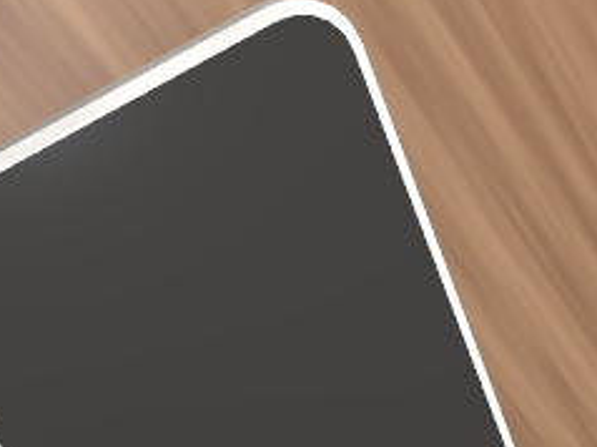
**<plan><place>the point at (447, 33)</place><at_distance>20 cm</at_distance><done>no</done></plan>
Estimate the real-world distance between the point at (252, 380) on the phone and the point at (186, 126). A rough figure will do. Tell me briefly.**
That's roughly 4 cm.

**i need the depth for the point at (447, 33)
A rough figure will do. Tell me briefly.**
Close to 15 cm.

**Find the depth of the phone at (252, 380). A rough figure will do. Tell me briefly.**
Its depth is about 14 cm.

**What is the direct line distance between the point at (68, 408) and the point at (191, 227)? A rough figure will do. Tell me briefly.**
It's about 3 cm.

